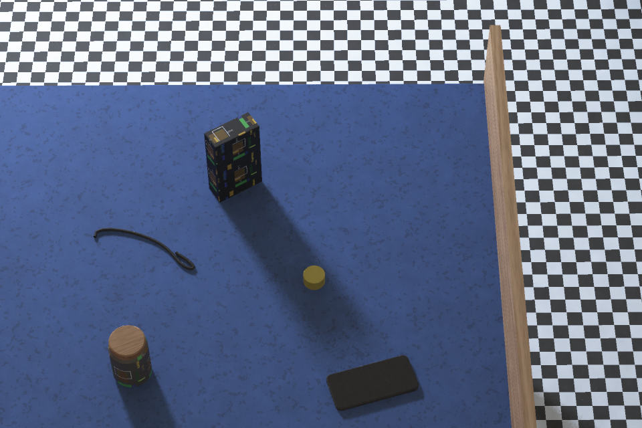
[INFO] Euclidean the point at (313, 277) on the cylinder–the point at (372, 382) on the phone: 0.23 metres.
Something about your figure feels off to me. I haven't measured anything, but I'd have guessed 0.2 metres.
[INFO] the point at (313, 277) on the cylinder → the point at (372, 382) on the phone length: 0.23 metres.
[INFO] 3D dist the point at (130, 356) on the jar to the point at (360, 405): 0.4 metres.
